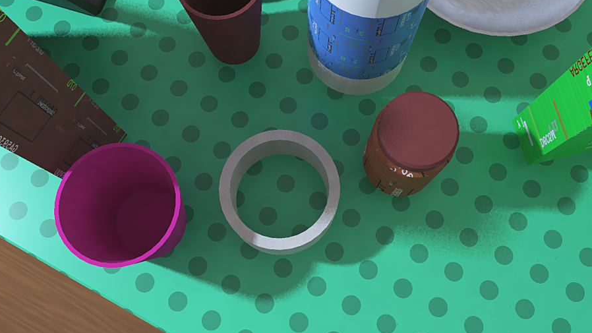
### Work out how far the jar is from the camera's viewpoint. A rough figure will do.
44 centimeters

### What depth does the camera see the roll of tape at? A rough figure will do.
52 centimeters

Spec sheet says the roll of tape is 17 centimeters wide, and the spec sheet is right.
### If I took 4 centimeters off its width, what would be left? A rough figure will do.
13 centimeters

